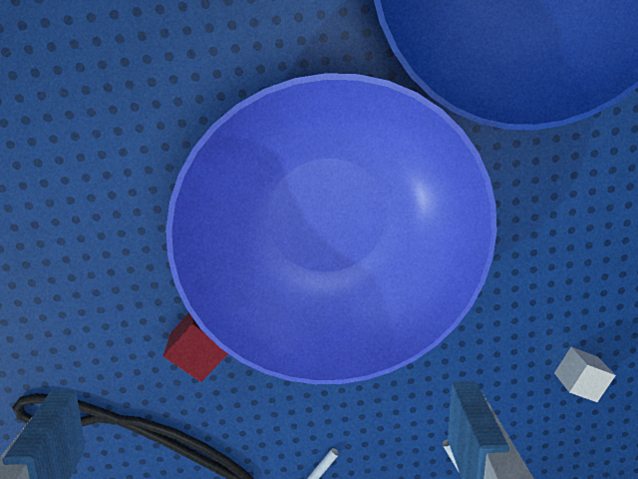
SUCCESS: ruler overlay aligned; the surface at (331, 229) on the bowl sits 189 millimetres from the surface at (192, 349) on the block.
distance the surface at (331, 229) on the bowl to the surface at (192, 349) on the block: 189 millimetres
